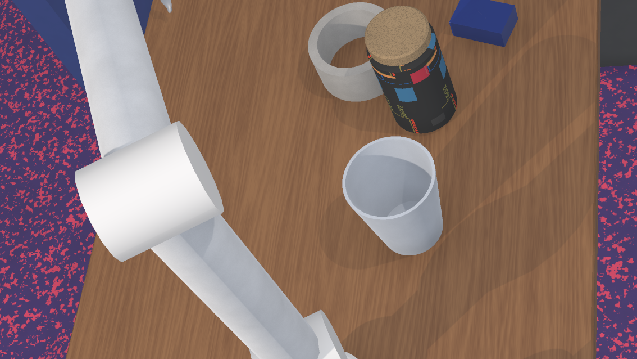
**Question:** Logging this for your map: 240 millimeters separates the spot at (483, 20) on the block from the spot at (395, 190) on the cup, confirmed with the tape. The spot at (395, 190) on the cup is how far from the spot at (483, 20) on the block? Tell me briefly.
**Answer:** It comes to 240 millimeters.

